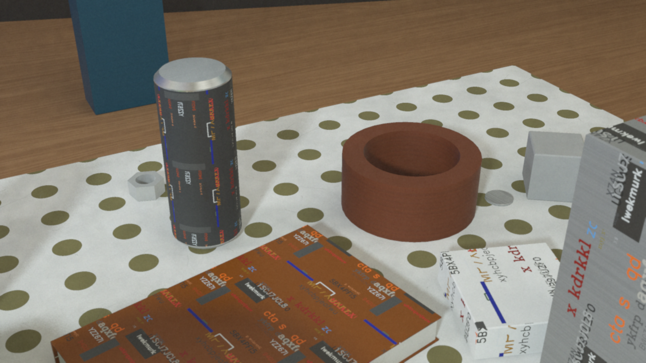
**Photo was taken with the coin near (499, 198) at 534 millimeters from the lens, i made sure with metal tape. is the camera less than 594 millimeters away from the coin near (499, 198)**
yes

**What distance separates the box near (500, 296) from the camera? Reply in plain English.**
The depth is 408 millimeters.

